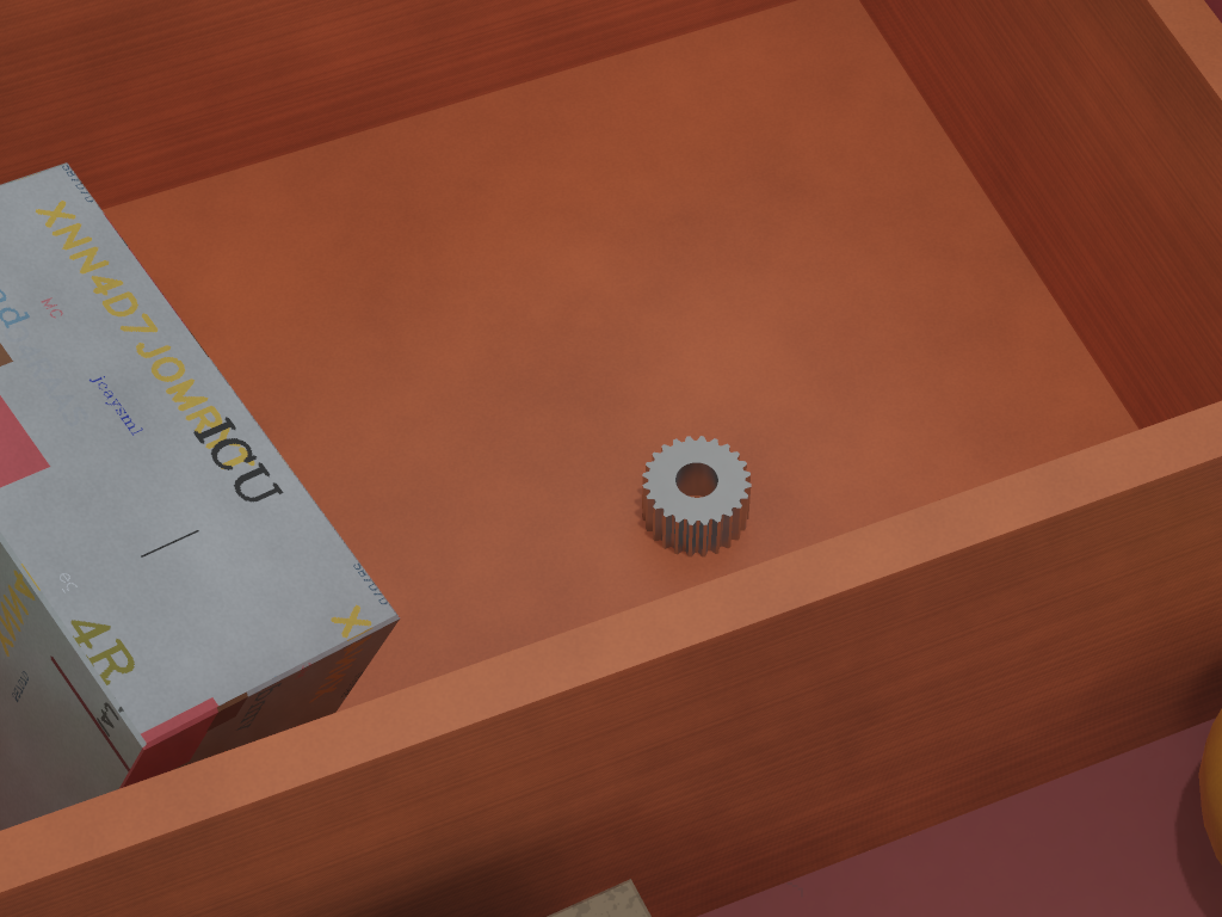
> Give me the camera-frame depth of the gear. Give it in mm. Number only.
620
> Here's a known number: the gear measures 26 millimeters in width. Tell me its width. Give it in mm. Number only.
26
